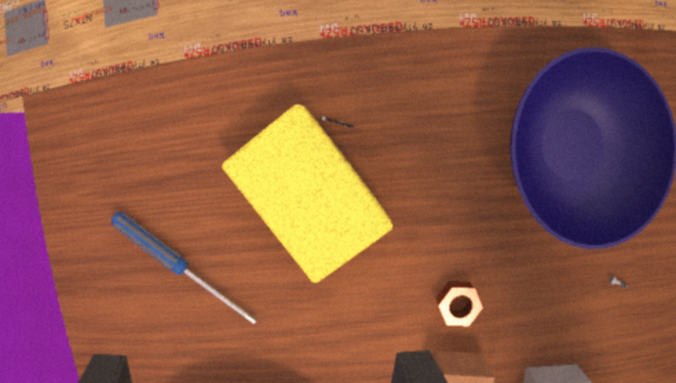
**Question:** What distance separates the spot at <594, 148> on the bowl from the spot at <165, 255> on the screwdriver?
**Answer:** 0.366 metres

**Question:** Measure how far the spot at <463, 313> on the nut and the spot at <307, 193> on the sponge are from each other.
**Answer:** 0.166 metres

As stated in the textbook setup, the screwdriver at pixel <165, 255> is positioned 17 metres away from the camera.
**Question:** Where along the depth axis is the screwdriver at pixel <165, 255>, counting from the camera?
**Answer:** Roughly 0.383 metres. The 17 metres figure must have the wrong number or unit.

